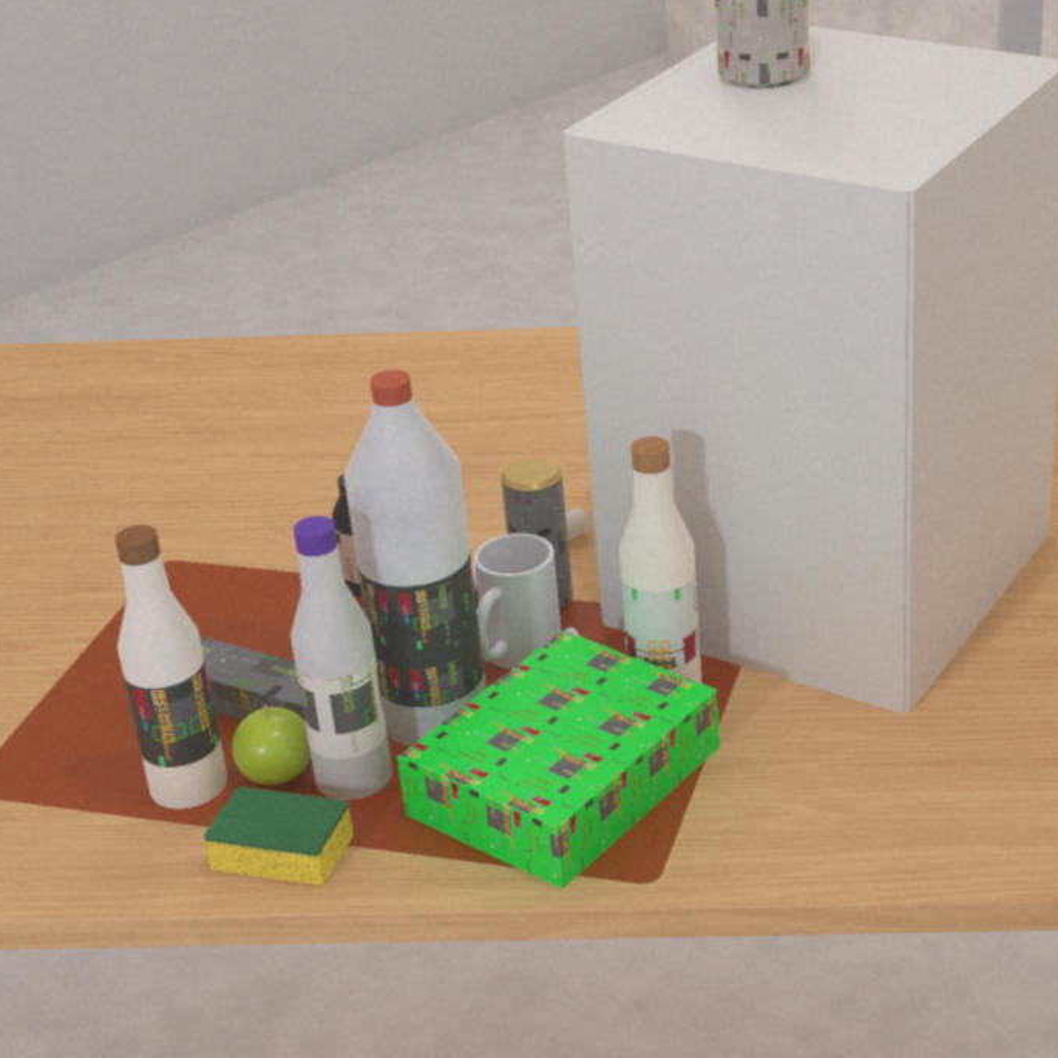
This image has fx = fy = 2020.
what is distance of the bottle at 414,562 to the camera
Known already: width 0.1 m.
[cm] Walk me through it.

Actual size ≈ 10.0 cm, as given
Edges: (357, 564), (468, 547)
Size in pixels = √((468 − 357)² + (564 − 547)²) = 112 px
Depth = focal length × actual size ÷ size in pixels = 2020 × 10.0 ÷ 112 = 180.4 cm
